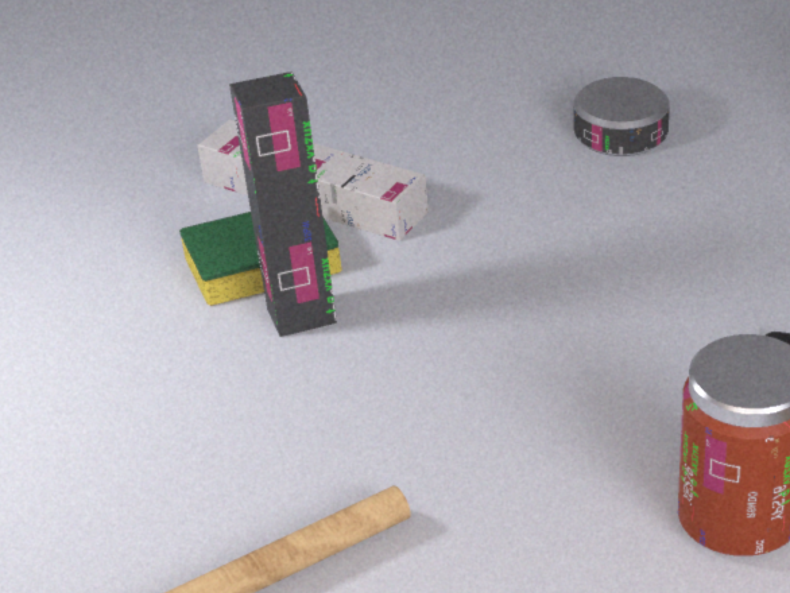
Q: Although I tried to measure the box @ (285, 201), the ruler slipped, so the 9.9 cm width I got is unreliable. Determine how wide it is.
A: 4.9 cm
